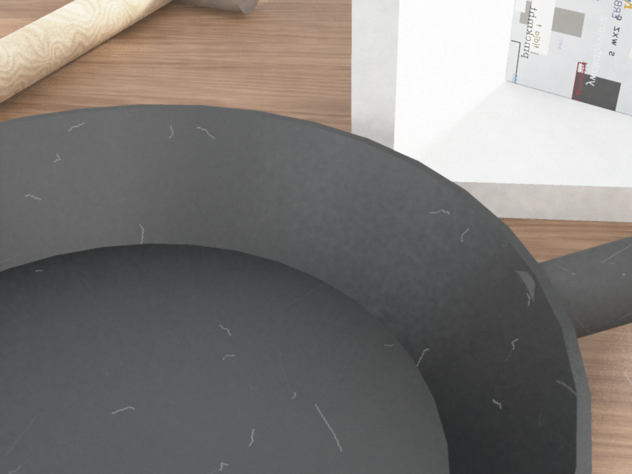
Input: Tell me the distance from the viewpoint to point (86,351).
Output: 25.3 centimetres.
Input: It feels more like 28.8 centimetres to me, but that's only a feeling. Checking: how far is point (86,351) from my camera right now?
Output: 25.3 centimetres.
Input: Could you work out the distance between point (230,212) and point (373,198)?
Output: 5.4 centimetres.
